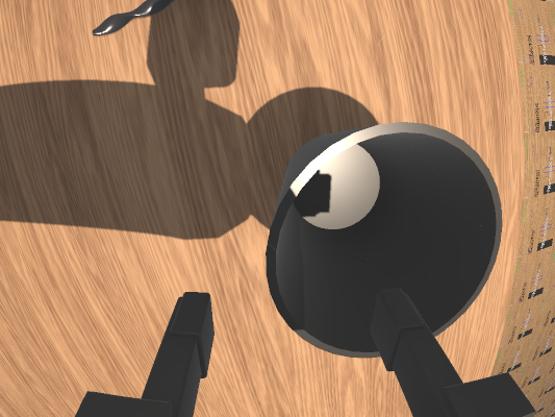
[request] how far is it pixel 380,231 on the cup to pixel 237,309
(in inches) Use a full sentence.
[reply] Between pixel 380,231 on the cup and pixel 237,309, the distance is 4.3in.
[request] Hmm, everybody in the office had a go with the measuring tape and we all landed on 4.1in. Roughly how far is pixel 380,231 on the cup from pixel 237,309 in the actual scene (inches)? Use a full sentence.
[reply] The 3D distance between pixel 380,231 on the cup and pixel 237,309 comes to 4.1in.
